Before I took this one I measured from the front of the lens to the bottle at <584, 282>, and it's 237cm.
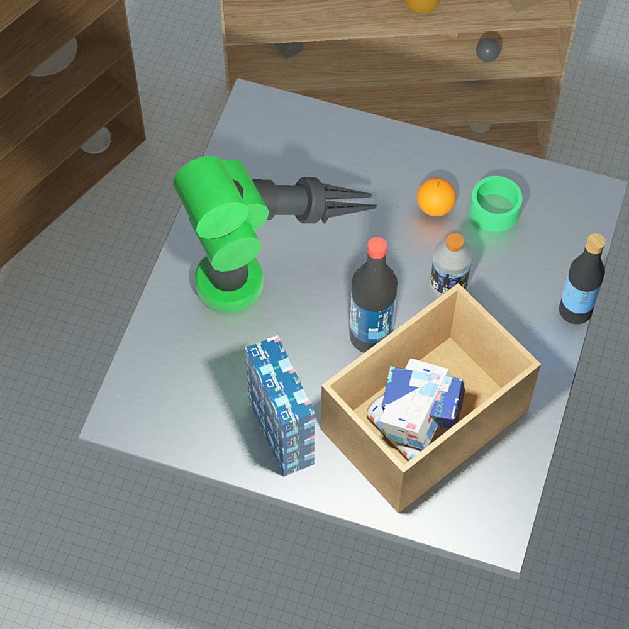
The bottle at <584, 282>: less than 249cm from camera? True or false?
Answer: True.
